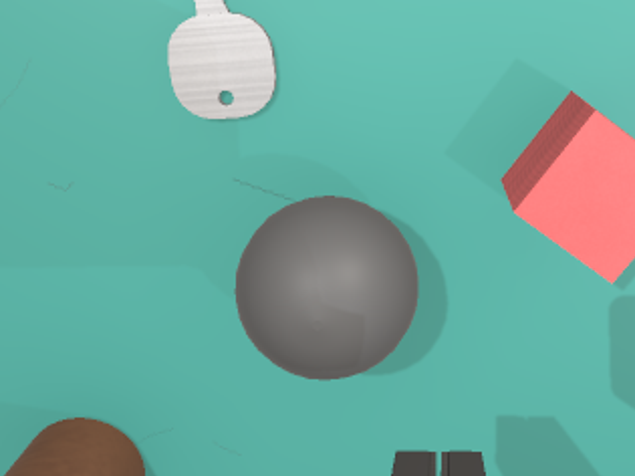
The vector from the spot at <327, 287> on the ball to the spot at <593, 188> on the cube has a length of 0.07 m.
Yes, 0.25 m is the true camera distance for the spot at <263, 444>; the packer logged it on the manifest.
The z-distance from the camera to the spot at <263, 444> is 0.25 m.
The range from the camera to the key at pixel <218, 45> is 0.21 m.
